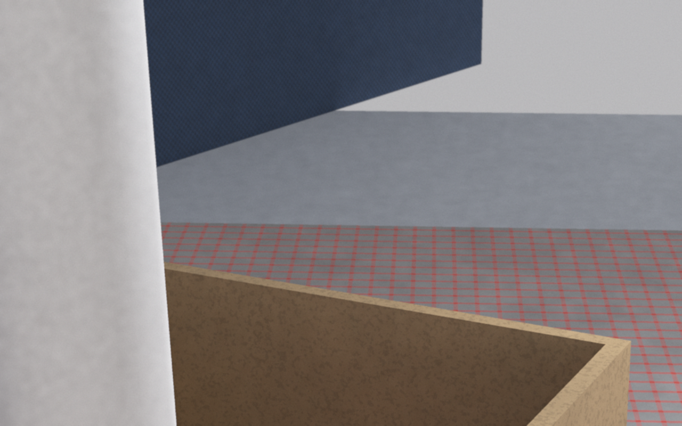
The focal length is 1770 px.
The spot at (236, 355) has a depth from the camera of 1.234 meters.
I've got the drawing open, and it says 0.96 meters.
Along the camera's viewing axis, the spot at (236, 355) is 0.96 meters out.
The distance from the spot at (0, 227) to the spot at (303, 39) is 3.656 meters.
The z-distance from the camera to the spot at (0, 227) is 0.546 meters.
